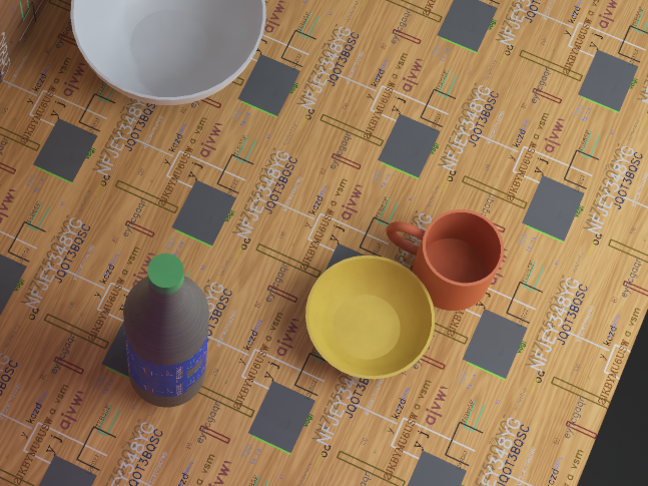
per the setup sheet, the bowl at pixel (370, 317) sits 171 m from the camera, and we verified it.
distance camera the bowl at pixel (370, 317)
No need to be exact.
It looks closer to 171 cm, so I'd double-check that 171 m.
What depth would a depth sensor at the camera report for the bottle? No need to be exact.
149 cm.
